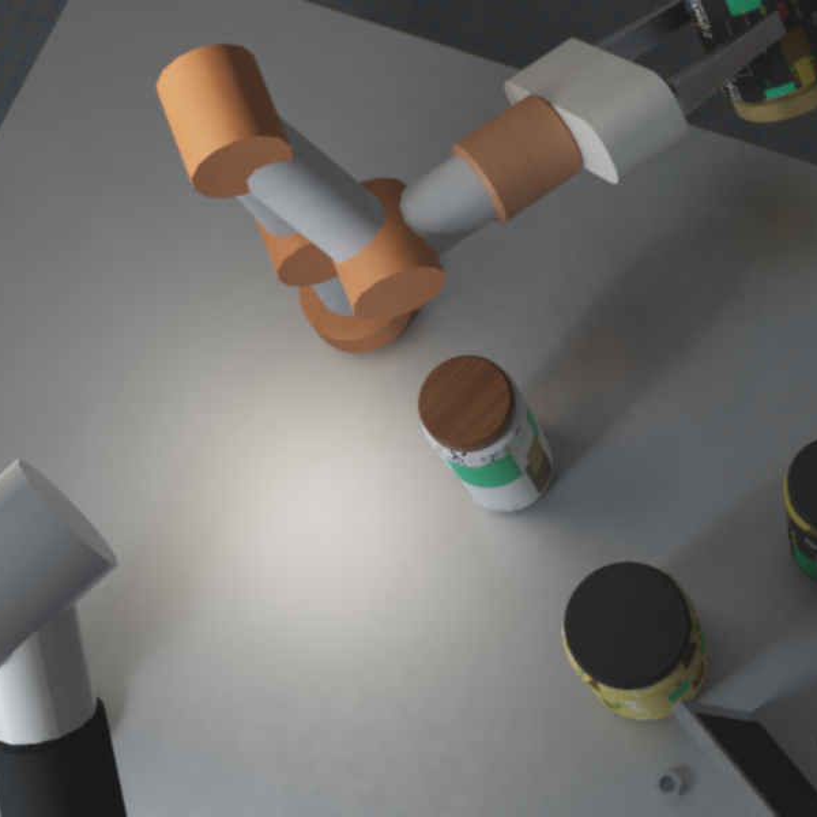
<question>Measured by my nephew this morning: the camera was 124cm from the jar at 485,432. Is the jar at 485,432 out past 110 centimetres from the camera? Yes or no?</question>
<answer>yes</answer>
